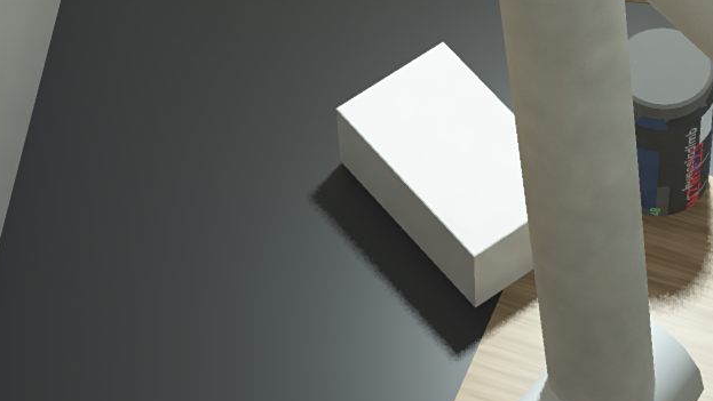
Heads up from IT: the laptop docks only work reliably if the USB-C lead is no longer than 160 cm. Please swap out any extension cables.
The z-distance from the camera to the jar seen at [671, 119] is 186 cm.
